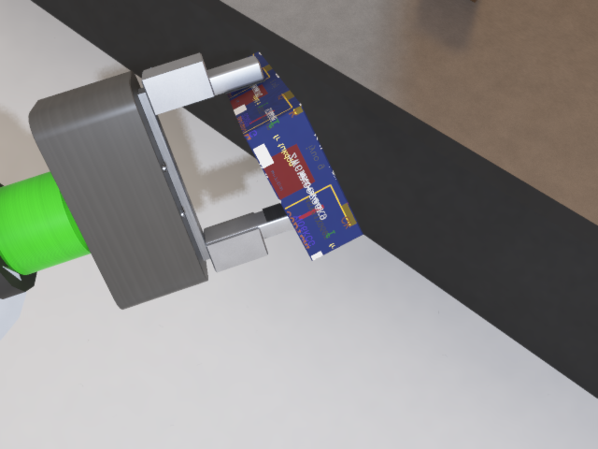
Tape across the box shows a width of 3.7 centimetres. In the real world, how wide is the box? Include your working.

Actual span ≈ 3.7 cm (from the question)
So the width is 3.7 cm.
